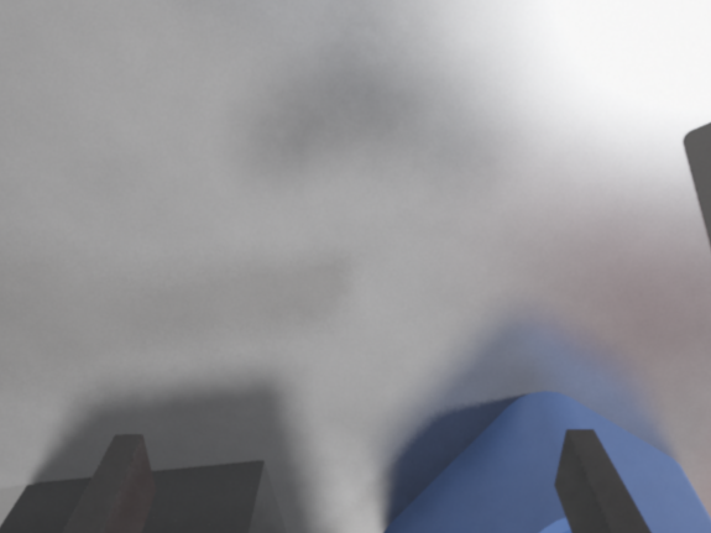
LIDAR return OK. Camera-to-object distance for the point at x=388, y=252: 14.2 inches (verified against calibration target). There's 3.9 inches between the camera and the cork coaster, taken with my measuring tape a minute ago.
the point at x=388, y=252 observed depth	14.2 inches
